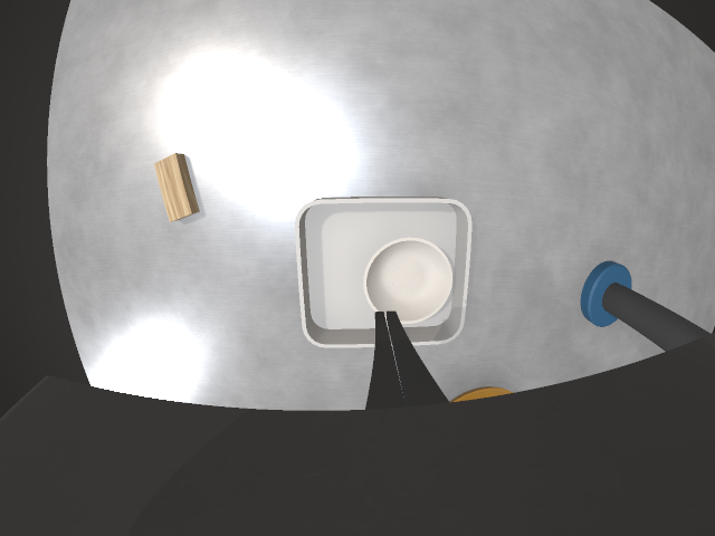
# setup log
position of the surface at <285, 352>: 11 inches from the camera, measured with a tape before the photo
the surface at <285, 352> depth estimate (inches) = 11
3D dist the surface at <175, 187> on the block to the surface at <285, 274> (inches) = 5
